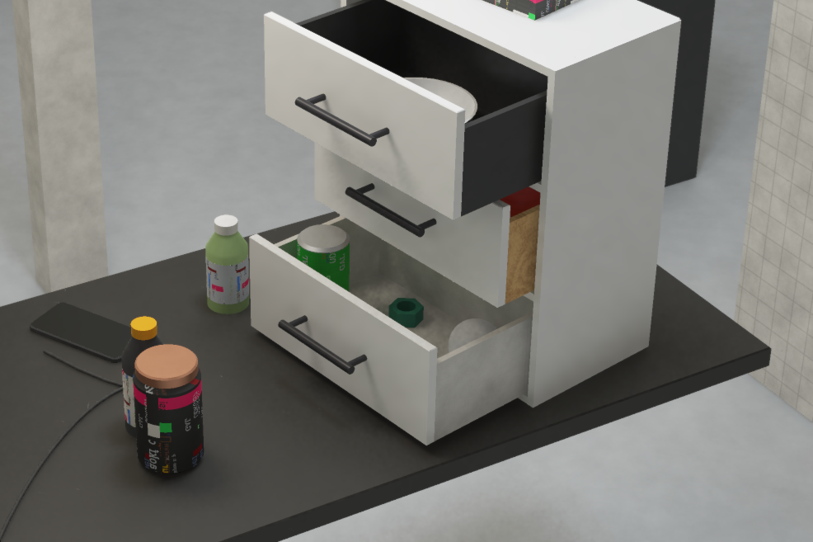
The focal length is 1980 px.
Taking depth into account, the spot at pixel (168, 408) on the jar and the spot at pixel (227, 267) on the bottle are 0.35 m apart.
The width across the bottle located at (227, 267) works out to 0.05 m.
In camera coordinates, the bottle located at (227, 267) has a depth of 2.54 m.
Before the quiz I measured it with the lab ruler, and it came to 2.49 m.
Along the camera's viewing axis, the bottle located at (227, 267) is 2.49 m out.
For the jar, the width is 0.07 m.
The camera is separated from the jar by 2.19 m.
